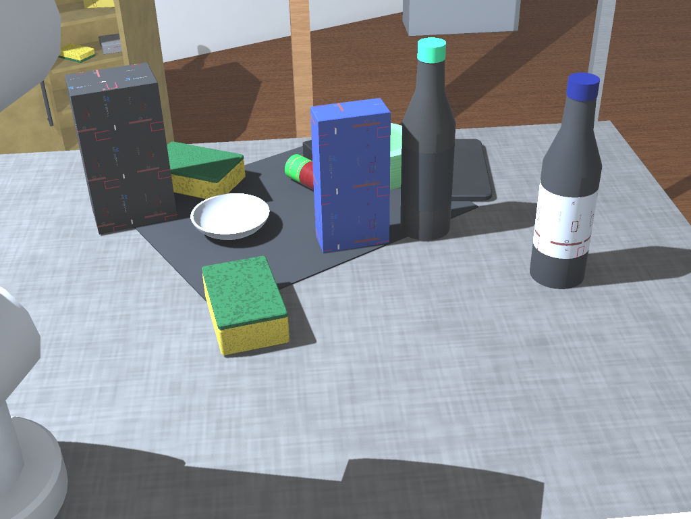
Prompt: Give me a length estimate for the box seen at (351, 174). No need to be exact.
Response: 17 centimetres

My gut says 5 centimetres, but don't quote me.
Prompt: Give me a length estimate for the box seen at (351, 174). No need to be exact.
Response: 17 centimetres

